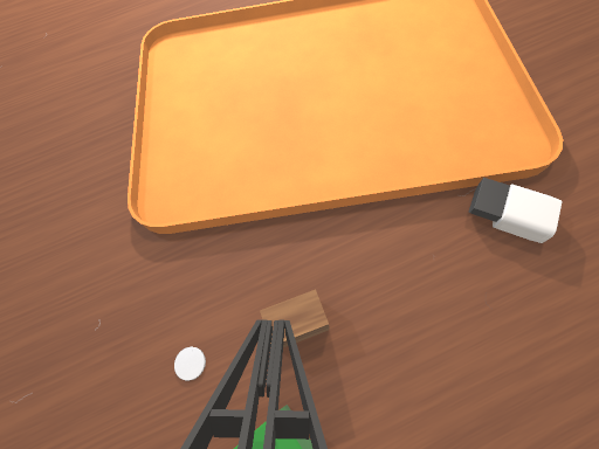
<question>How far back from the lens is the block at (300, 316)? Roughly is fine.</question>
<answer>Around 18 centimeters</answer>
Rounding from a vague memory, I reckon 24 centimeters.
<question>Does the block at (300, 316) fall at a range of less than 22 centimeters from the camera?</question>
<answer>Yes</answer>
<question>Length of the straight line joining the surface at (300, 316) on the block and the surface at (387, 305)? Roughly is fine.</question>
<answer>Around 6 centimeters</answer>
